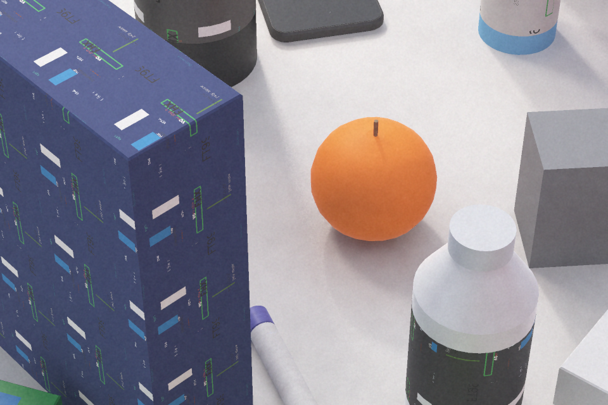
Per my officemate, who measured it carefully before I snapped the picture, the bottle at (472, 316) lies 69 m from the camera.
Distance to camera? 69 m can't be right. It looks like about 68.9 centimeters.
